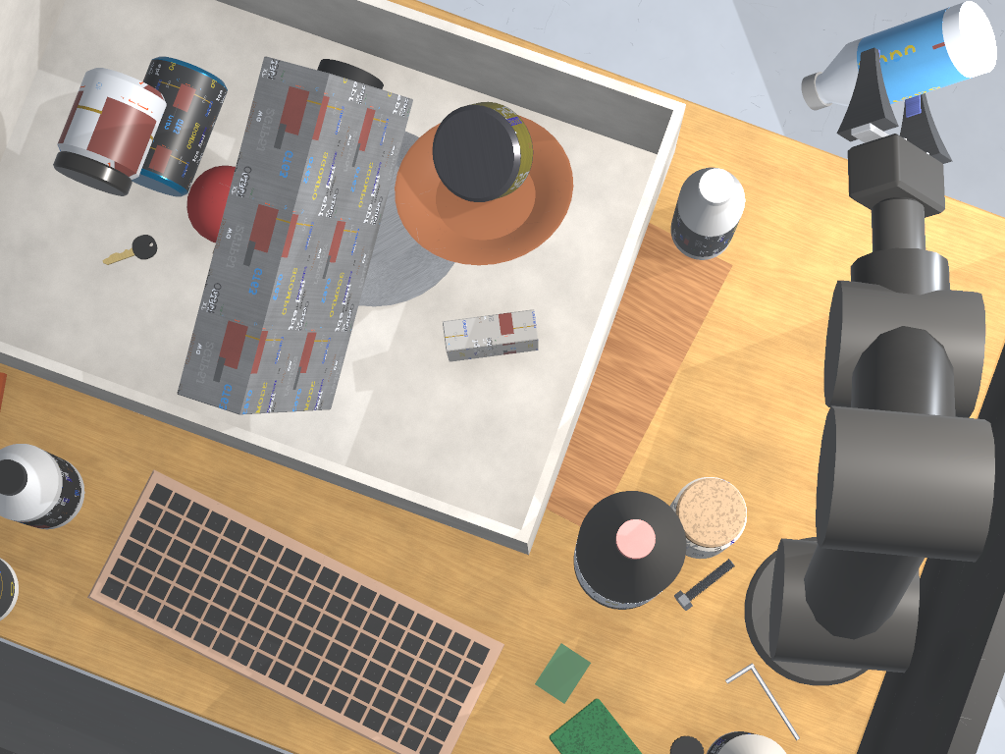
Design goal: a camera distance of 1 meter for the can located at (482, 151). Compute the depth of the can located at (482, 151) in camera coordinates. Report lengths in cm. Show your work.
Real span ~ 8.9 cm
Endpoints: (434, 164), (531, 139)
Span in the image = sqrt((531 - 434)**2 + (164 - 139)**2) = 100 px
Focal length ~ 2190 px
Depth = focal length * real span / span in the image = 2190 * 8.9 / 100 = 194.9 cm
